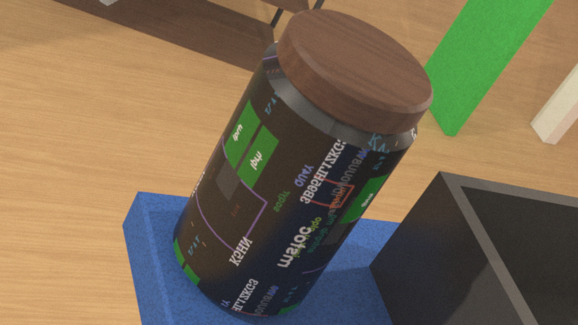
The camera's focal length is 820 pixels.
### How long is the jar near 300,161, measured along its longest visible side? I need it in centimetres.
14.4 cm

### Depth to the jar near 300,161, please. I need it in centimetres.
33.1 cm

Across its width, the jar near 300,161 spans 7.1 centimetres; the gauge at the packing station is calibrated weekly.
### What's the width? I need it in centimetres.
7.1 cm

